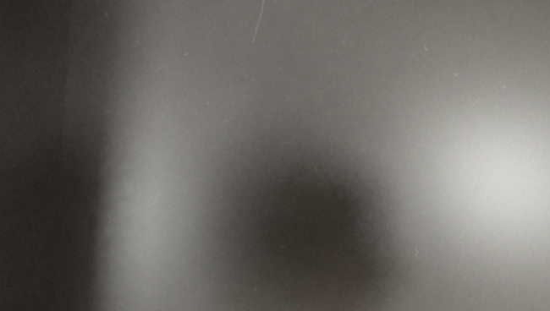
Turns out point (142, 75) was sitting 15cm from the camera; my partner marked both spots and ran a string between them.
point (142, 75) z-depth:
15cm
